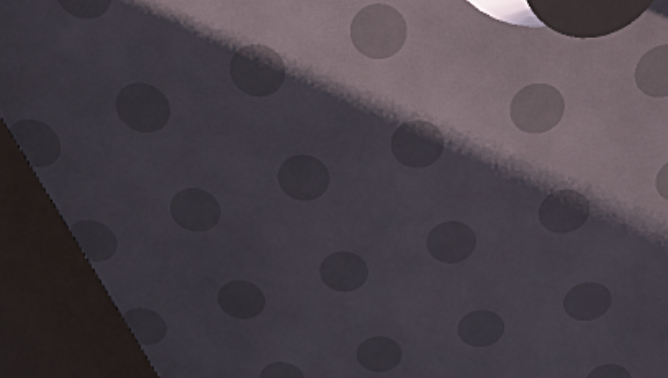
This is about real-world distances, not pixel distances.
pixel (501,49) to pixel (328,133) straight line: 0.09 m.
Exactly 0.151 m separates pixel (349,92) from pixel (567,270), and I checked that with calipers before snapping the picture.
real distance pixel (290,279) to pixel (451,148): 0.113 m.
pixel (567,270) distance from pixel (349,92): 0.151 m.
